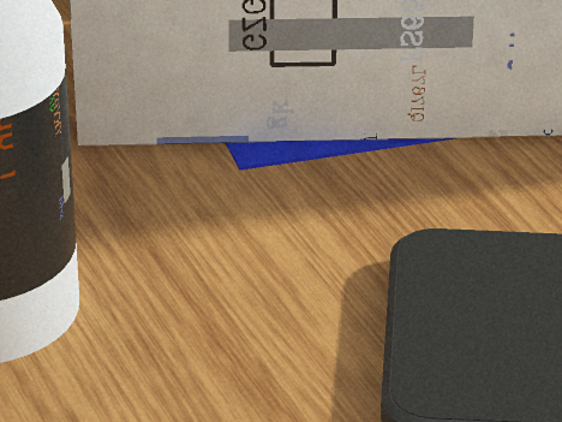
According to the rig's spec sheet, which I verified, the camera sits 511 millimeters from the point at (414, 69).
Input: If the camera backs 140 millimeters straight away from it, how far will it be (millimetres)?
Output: 651
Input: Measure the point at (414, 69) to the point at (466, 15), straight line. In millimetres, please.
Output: 19
